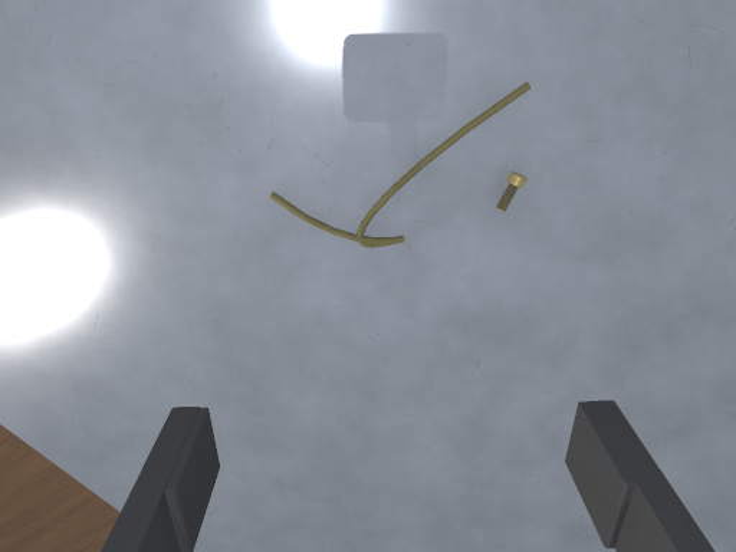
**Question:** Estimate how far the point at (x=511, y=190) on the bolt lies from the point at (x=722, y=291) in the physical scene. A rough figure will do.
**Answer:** About 20 cm

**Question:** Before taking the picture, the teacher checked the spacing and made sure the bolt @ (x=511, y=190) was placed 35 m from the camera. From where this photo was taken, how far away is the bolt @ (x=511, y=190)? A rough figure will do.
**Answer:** That 35 m doesn't fit this picture. I'd estimate 35 cm.

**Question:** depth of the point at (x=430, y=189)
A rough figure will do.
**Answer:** About 36 cm

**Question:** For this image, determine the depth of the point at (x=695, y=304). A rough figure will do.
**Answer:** About 40 cm

